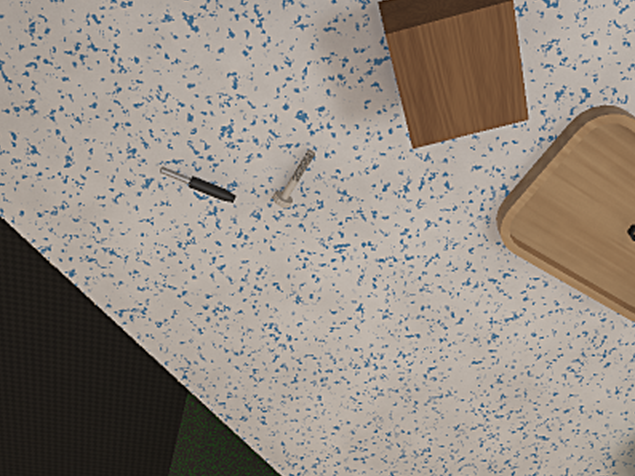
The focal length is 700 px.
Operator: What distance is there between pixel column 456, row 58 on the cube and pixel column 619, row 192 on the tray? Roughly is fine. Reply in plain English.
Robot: They're about 7 in apart.
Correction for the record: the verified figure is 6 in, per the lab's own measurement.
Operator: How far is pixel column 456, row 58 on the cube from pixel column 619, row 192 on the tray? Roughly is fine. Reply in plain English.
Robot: That's given as 6 in.
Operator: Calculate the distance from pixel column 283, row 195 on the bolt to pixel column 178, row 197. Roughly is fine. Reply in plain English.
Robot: I get 2 in.
